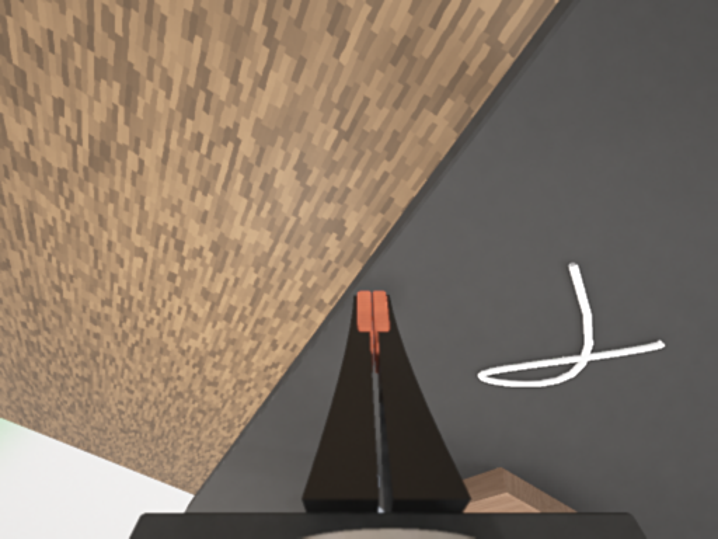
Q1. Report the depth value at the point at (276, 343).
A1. Roughly 170 centimetres

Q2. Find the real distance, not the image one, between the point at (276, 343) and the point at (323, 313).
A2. Roughly 41 centimetres

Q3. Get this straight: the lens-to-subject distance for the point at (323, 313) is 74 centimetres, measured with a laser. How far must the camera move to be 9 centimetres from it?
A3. 65 centimetres

